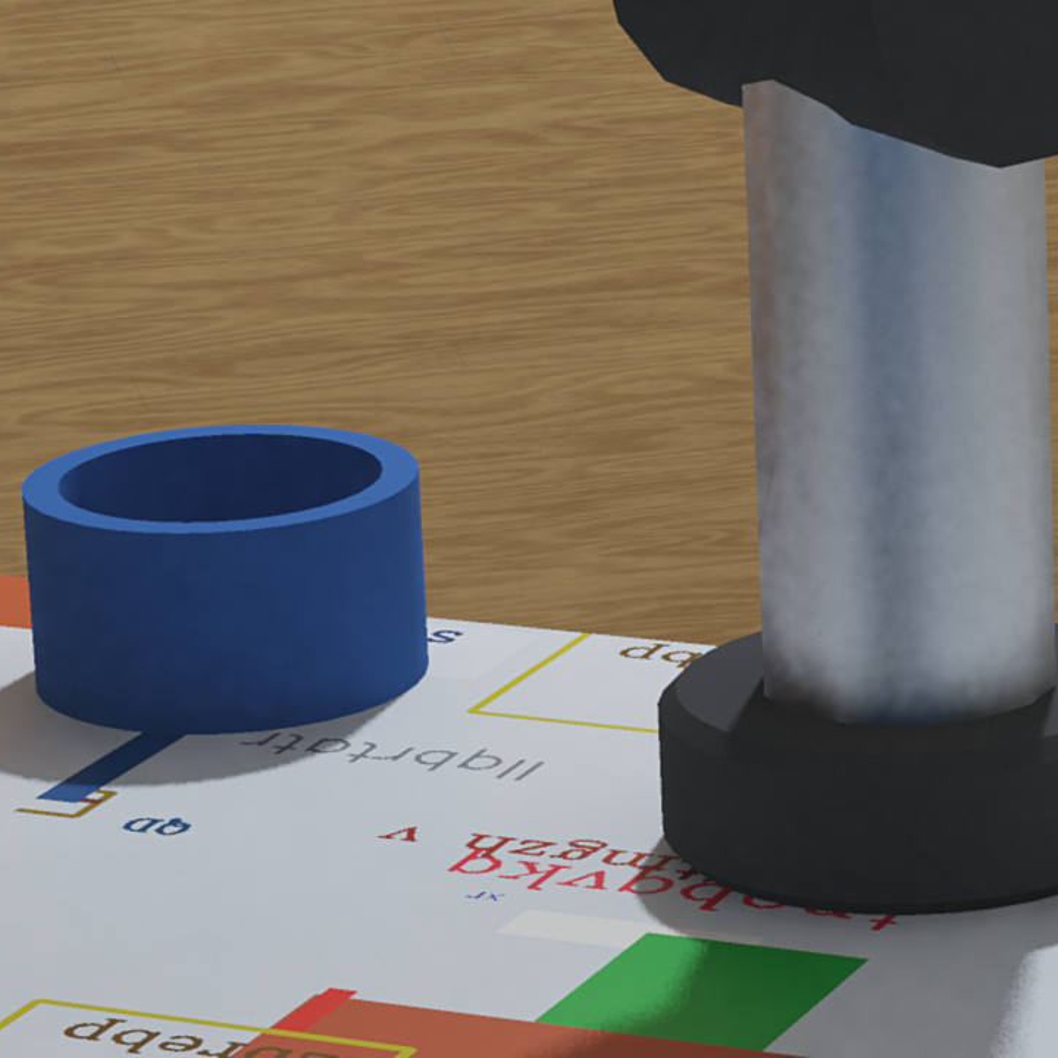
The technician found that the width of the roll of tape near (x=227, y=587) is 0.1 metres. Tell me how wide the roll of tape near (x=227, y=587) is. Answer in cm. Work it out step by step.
True span ≈ 10.0 cm, as given
No estimate is needed, so the answer is 10.0 cm.
